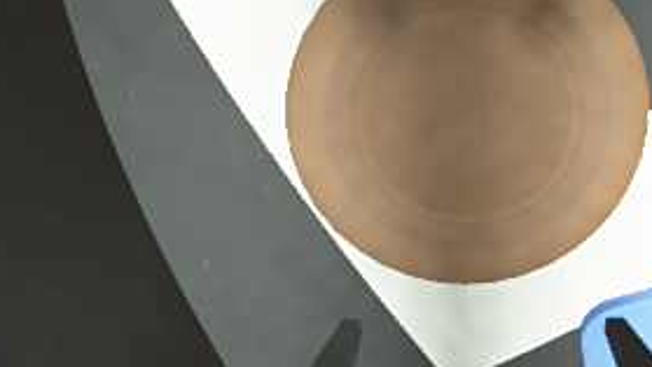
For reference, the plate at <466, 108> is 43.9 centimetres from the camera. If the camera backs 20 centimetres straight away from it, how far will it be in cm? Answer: 63.9 centimetres
